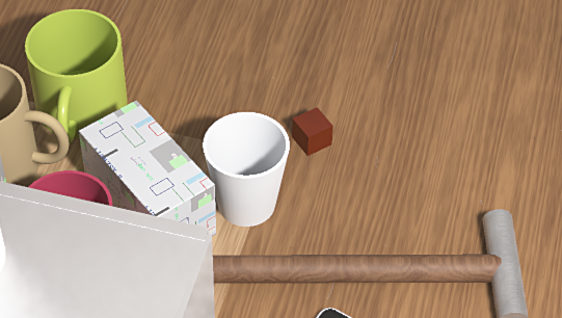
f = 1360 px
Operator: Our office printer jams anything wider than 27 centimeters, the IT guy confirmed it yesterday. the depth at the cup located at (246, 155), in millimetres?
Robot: 1255
